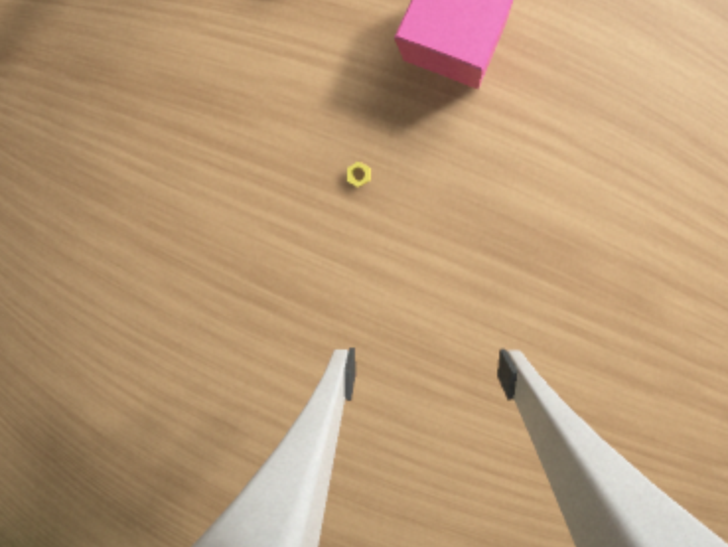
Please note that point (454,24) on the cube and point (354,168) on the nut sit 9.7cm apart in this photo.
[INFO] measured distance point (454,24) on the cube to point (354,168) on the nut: 9.7cm
